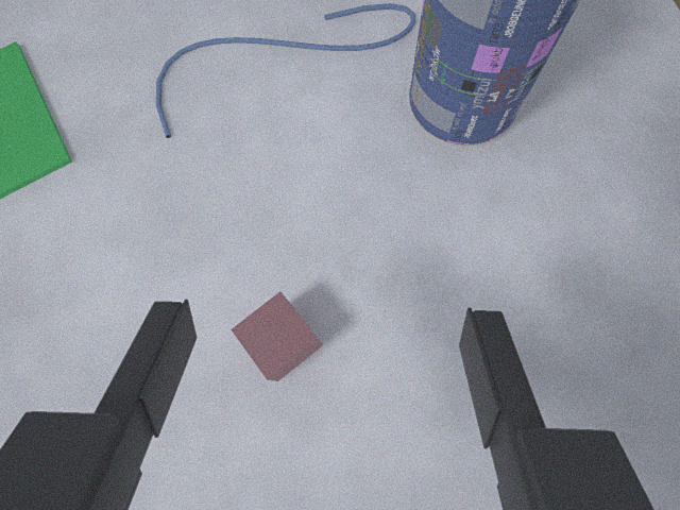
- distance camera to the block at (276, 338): 216 millimetres
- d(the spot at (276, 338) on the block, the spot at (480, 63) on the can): 156 millimetres
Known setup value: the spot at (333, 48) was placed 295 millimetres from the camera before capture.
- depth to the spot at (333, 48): 295 millimetres
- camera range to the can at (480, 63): 204 millimetres
